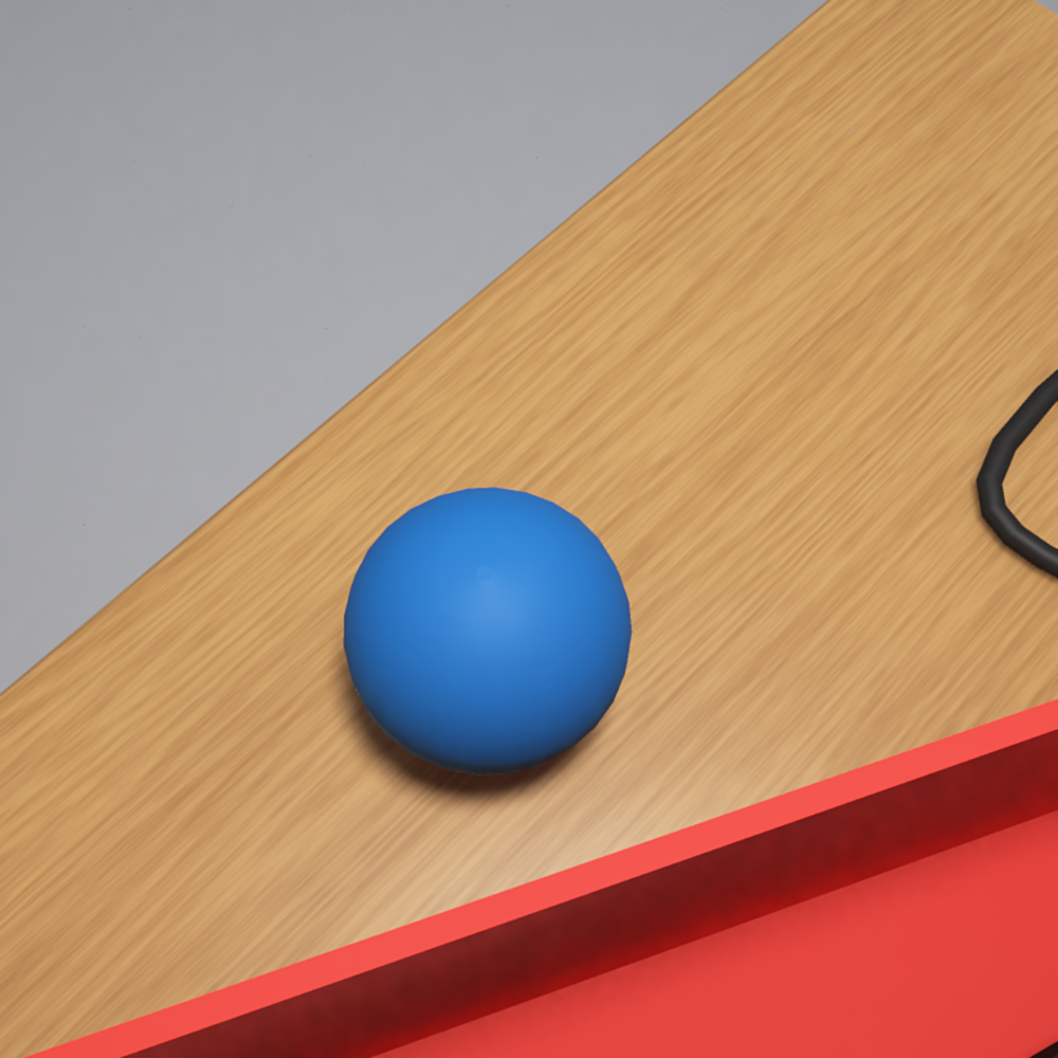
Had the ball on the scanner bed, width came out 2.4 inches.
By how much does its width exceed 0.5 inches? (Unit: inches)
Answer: 1.9 inches
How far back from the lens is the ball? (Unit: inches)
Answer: 10.6 inches
